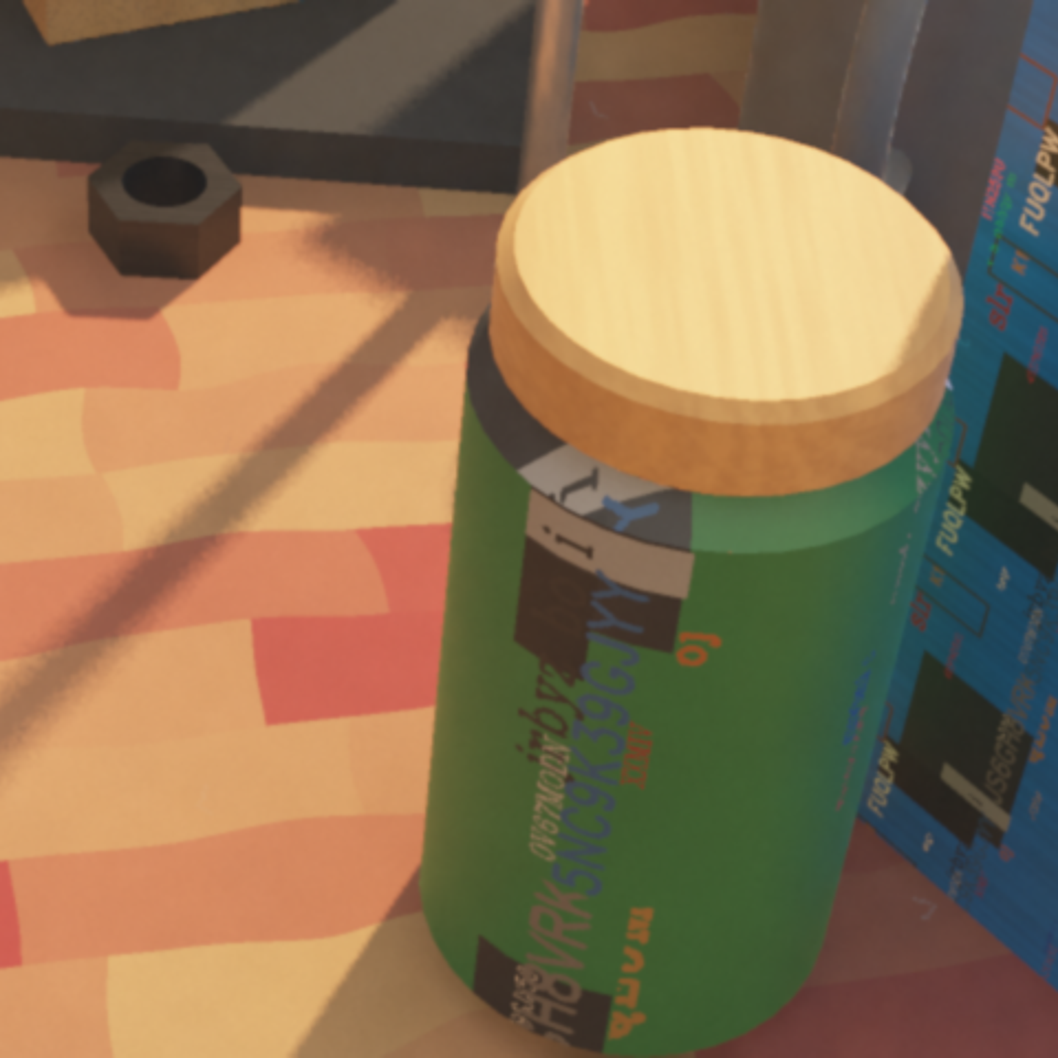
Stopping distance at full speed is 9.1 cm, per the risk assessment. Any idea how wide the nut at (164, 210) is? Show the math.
Distance from the camera ≈ 51.8 cm
Edges: (89, 210), (241, 210)
Size in the image = 241 - 89 = 152 px
Focal length ≈ 2710 px
Real size = distance from the camera × size in the image / focal length = 51.8 × 152 / 2710 = 2.9 cm
